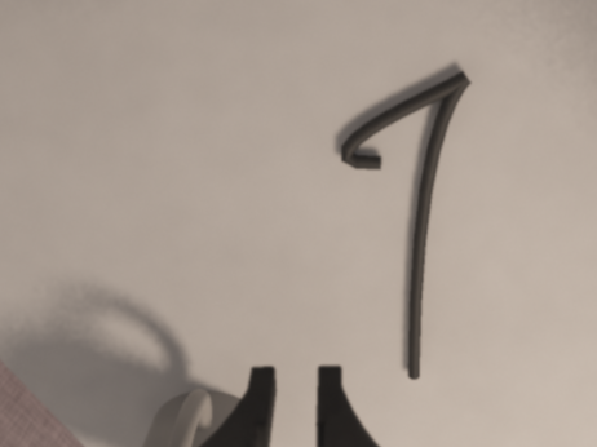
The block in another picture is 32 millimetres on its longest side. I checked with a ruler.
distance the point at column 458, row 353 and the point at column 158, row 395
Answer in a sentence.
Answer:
Measured in 3D, the distance from the point at column 458, row 353 to the point at column 158, row 395 is 177 millimetres.
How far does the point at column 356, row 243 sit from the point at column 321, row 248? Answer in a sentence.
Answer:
Between the point at column 321, row 248 and the point at column 356, row 243, the distance is 18 millimetres.
